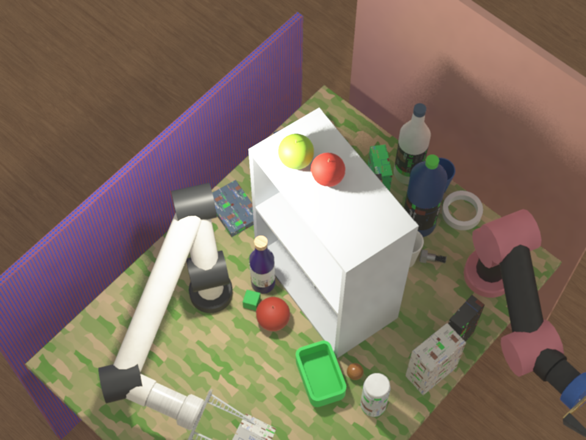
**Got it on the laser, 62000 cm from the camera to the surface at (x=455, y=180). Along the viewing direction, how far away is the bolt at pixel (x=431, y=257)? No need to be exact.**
It's about 273 cm away.

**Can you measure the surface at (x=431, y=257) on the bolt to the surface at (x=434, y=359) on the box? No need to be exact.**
Around 35 cm, point to point.

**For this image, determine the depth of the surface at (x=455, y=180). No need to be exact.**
I think there's been a mix-up: it looks like 314 cm, not 62000 cm.

